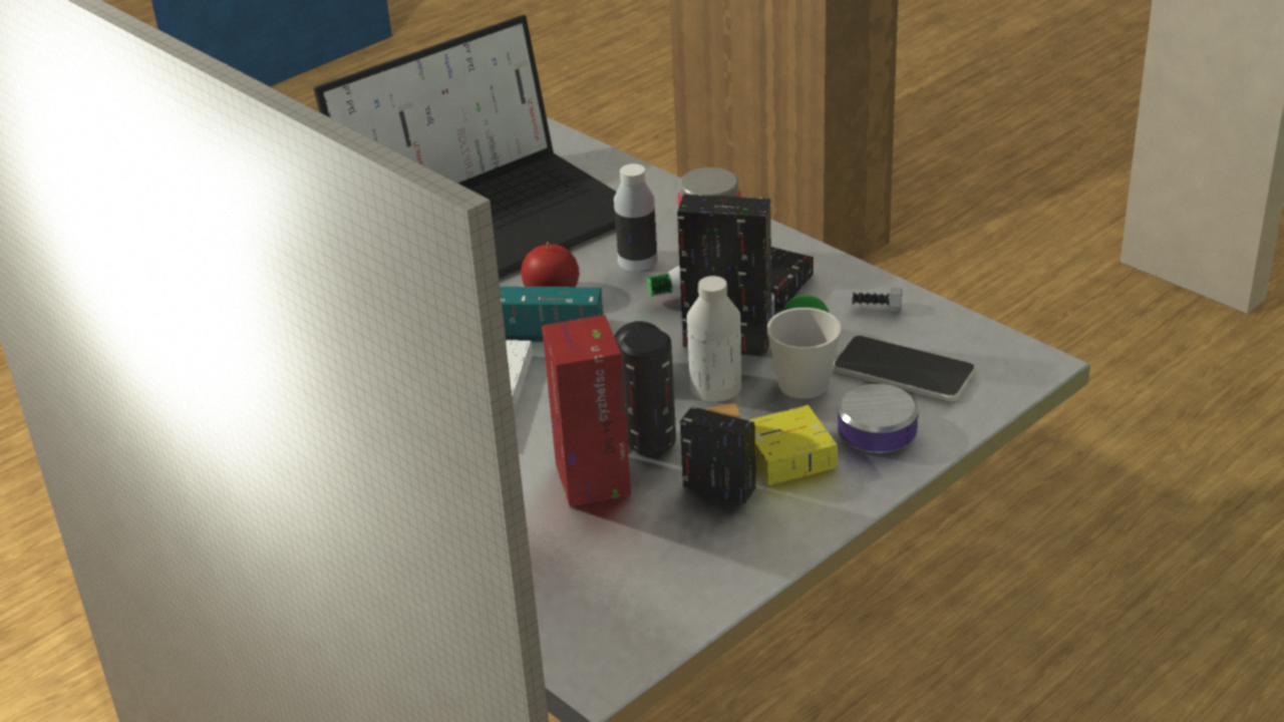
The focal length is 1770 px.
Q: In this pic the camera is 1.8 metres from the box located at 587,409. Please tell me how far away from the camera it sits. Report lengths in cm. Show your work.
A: Depth = 180.0 cm (from the question)
No estimate is needed, so the answer is 180.0 cm.
